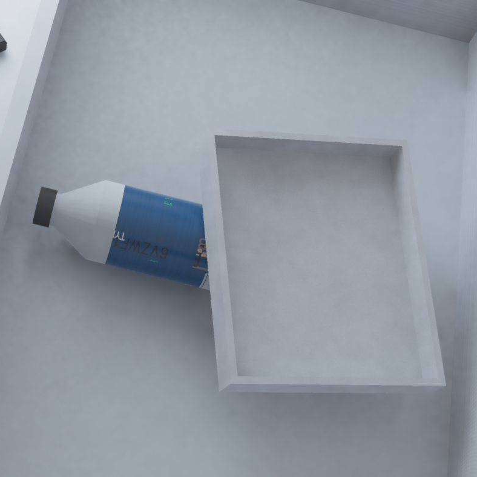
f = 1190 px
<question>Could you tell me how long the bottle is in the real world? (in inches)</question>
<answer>5.3</answer>
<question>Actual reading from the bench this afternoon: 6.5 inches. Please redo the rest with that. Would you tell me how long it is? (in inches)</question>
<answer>6.5</answer>
